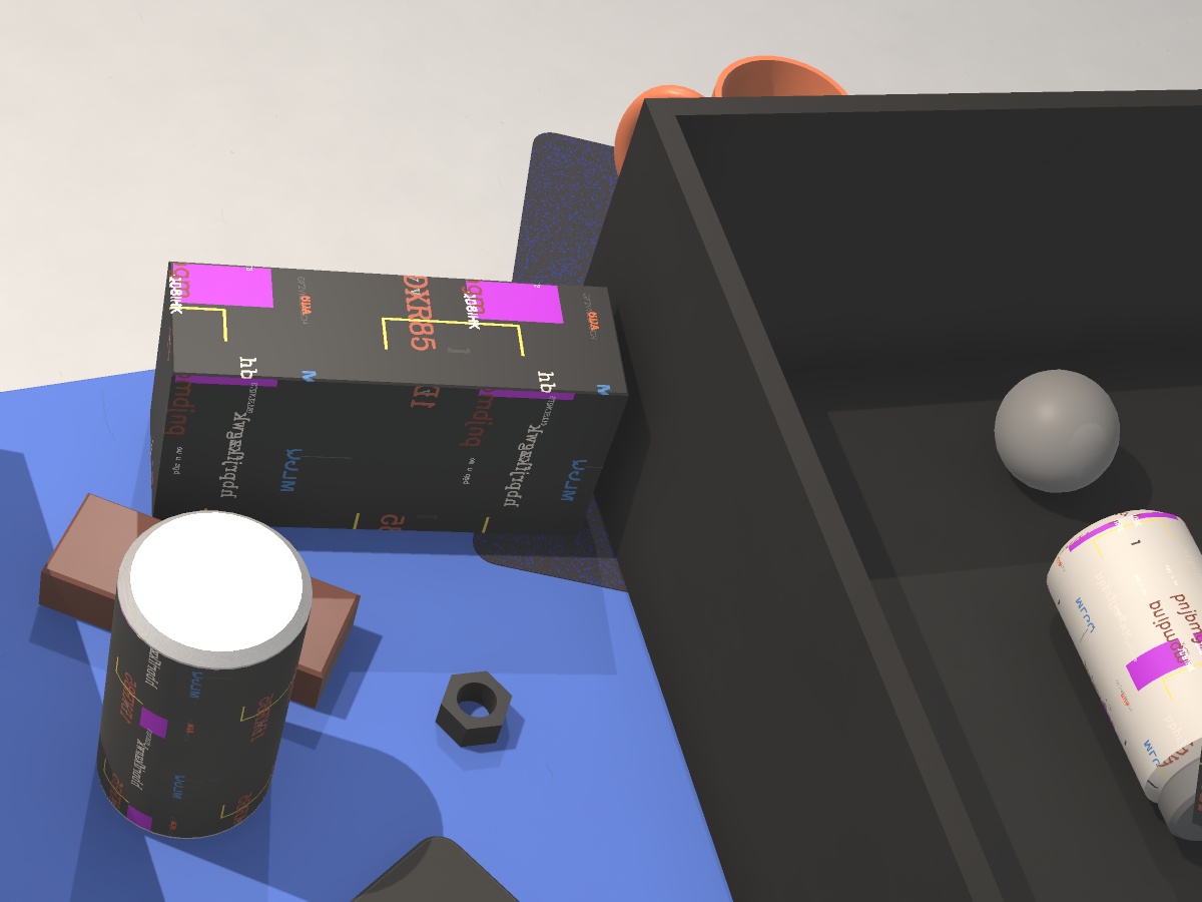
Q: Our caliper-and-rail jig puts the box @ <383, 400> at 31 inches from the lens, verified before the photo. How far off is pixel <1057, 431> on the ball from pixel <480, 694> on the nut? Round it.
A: Approximately 10 inches
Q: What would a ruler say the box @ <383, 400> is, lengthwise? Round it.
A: Approximately 7 inches
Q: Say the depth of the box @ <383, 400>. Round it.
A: 31 inches
